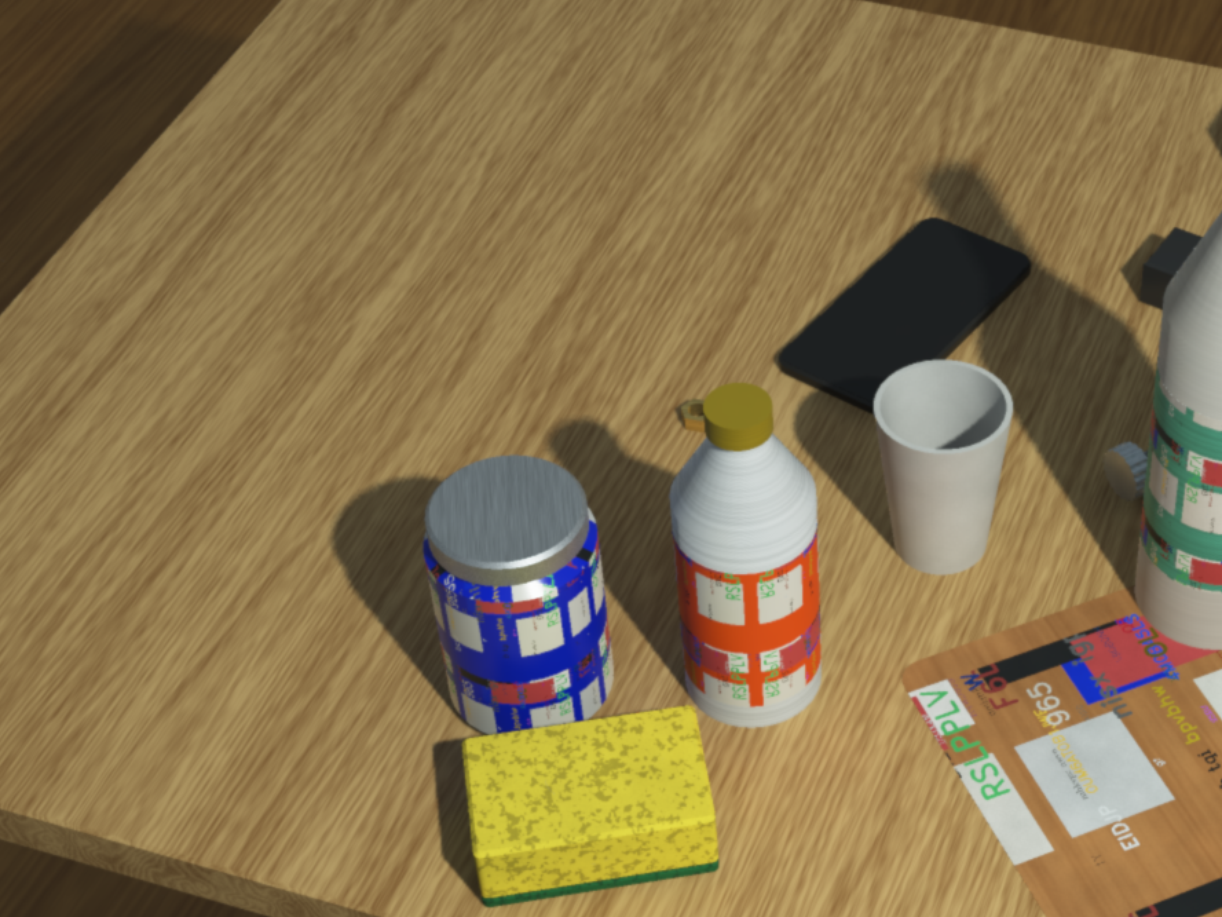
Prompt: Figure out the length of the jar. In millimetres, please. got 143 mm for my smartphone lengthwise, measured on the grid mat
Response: 127 mm

